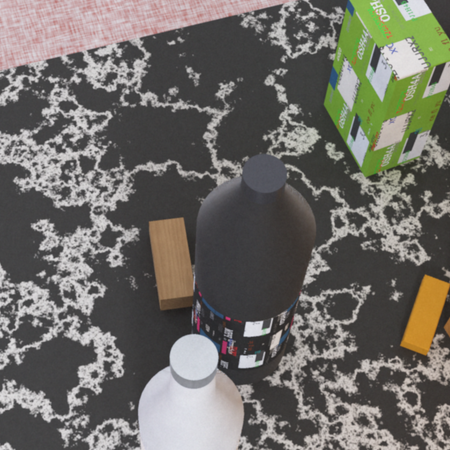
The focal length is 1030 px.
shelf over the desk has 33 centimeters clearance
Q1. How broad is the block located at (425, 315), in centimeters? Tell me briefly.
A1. Roughly 2.5 centimeters.

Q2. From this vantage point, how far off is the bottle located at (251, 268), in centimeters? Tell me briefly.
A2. Roughly 73 centimeters.

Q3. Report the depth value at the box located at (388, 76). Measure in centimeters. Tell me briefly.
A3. Looks like 90.9 centimeters.

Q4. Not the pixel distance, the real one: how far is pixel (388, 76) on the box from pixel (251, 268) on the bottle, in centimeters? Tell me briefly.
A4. That's roughly 27.4 centimeters.

